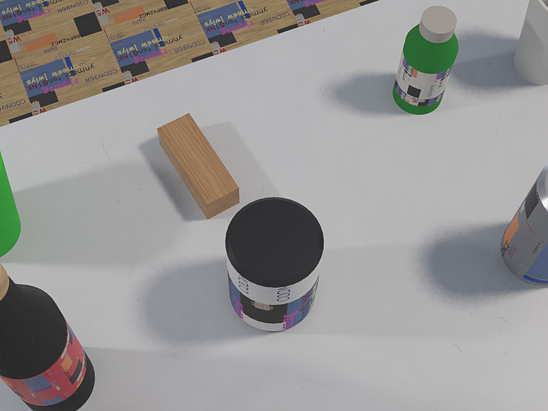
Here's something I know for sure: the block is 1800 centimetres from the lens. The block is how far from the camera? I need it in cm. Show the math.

1800 centimetres can't be right, so I'll go by the picture.
Physical span ~ 9.5 cm
Endpoints: (171, 121), (226, 209)
Span in pixels = sqrt((226 - 171)**2 + (209 - 121)**2) = 104 px
Focal length ~ 860 px
Depth = focal length * physical span / span in pixels = 860 * 9.5 / 104 = 78.6 cm
